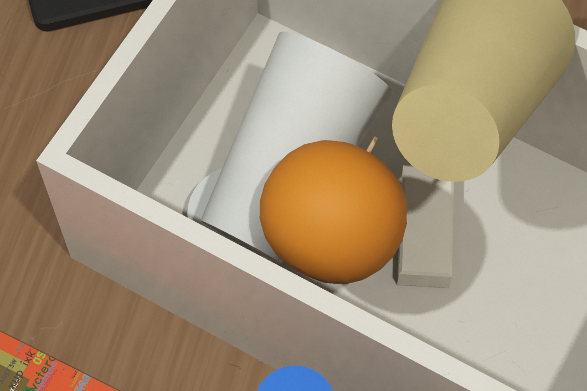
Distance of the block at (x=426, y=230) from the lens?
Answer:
~0.806 metres
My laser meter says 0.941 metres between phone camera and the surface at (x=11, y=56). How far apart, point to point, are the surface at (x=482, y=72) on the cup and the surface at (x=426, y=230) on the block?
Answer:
~0.166 metres
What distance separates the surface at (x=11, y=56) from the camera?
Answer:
0.941 metres
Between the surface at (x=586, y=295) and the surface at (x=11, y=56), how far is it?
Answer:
~0.39 metres
